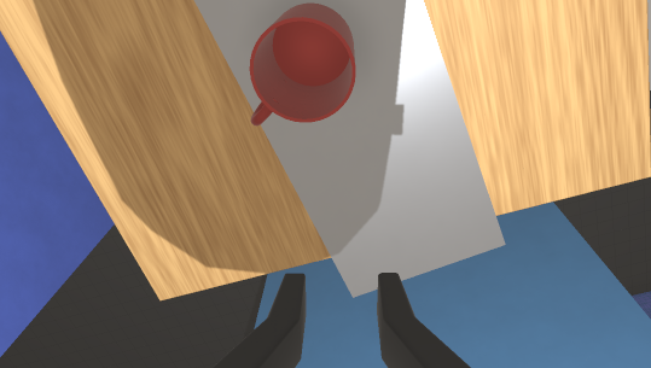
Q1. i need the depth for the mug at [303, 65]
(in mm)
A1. 494 mm

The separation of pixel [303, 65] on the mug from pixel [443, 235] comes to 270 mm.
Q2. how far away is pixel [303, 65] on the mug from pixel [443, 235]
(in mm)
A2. 270 mm

